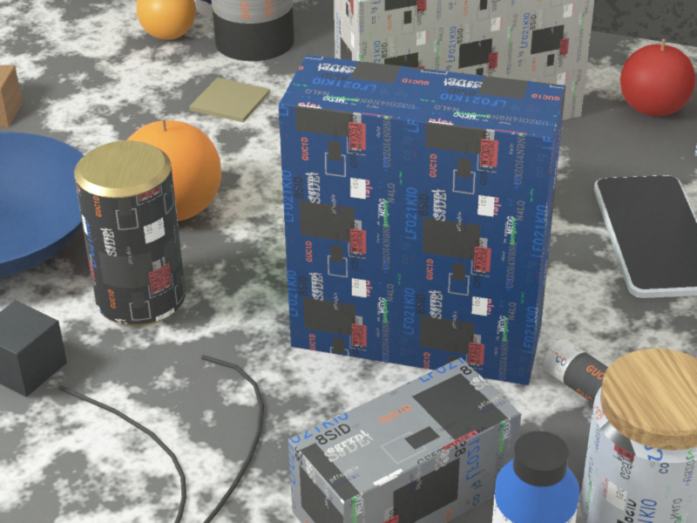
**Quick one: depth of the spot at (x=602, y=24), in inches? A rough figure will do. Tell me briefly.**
Along the camera's viewing axis, the spot at (x=602, y=24) is 60 inches out.

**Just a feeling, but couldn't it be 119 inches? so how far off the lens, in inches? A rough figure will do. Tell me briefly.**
The distance from the camera to the spot at (x=602, y=24) is 60 inches.

